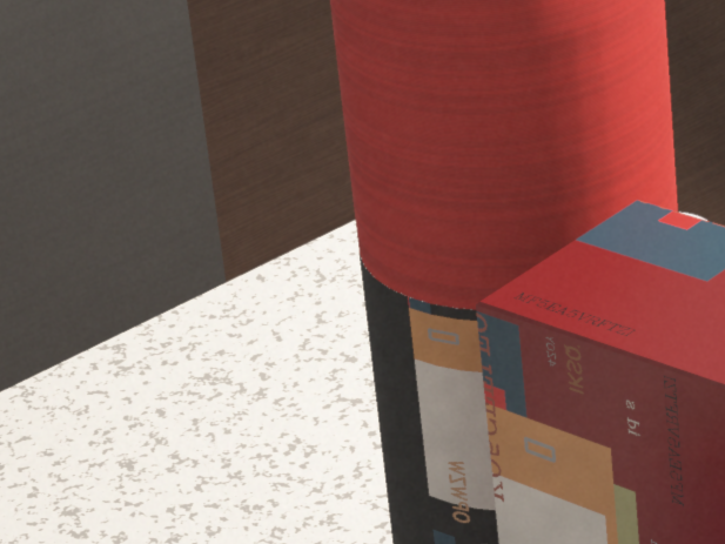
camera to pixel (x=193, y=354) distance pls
The camera is 118.4 cm from pixel (x=193, y=354).

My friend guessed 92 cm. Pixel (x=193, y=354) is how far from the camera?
It's roughly 118.4 cm from the lens.

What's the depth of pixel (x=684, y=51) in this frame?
It's roughly 360.7 cm from the lens.

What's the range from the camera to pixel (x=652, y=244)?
Looks like 81.1 cm.

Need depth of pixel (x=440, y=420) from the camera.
Roughly 89.5 cm from the viewpoint.

